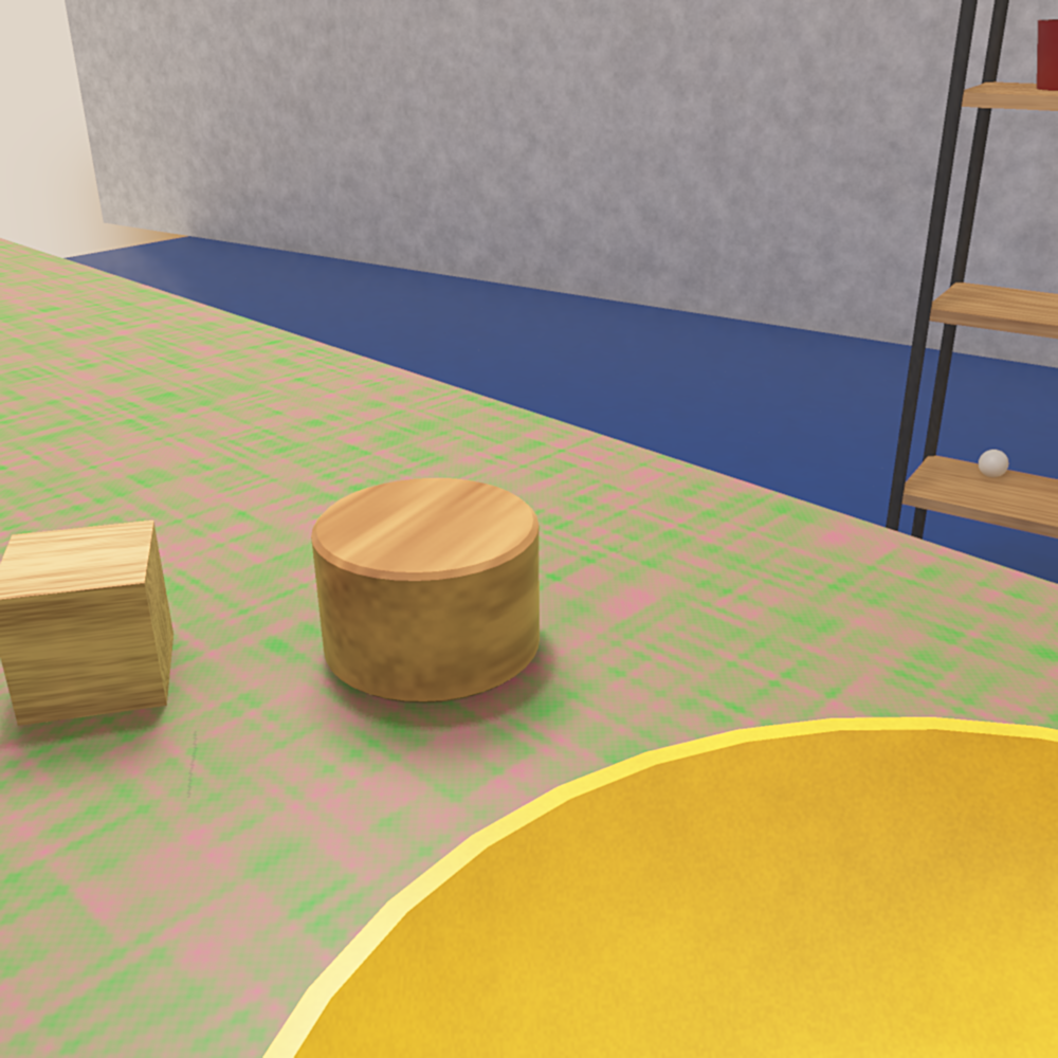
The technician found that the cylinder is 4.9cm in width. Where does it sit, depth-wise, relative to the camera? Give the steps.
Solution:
Physical span ≈ 4.9 cm (as stated)
Edges: (317, 590), (539, 590)
Apparent span = 539 - 317 = 222 px
Focal length ≈ 1120 px
Distance from the camera = focal length * physical span / apparent span = 1120 * 4.9 / 222 = 24.7 cm
